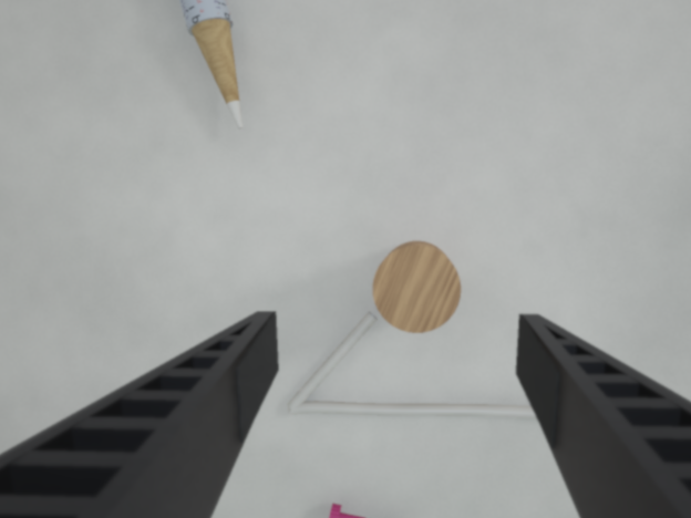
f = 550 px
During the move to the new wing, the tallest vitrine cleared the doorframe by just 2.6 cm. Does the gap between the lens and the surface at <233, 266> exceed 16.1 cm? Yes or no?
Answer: yes
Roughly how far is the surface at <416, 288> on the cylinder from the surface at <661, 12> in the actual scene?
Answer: 14.4 cm
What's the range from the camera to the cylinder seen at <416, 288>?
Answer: 18.4 cm
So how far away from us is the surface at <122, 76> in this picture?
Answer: 23.4 cm
